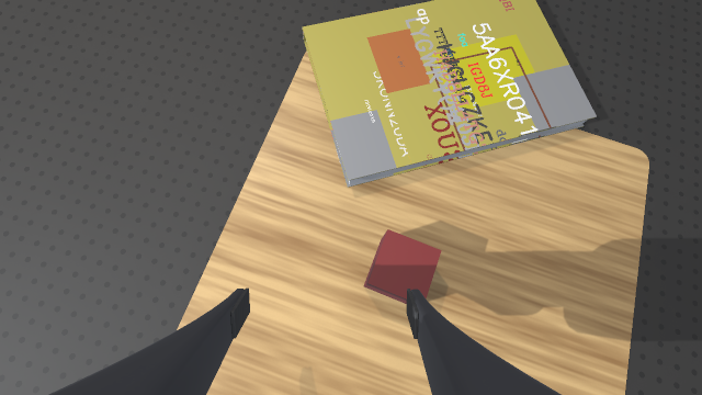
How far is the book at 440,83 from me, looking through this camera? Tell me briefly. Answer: I'd say 262 mm.
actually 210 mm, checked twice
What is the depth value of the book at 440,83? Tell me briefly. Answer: It's 210 mm.
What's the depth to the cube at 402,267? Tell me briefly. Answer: That's 165 mm.
